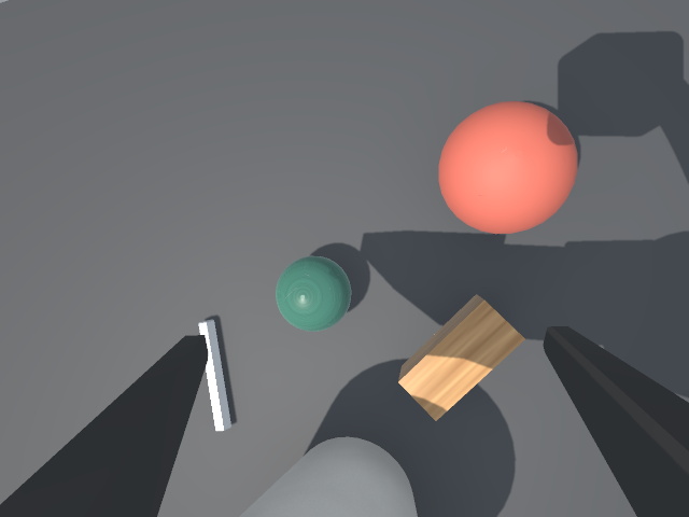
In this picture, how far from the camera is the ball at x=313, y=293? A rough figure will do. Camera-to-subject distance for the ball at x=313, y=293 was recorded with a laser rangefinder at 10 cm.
10 cm.

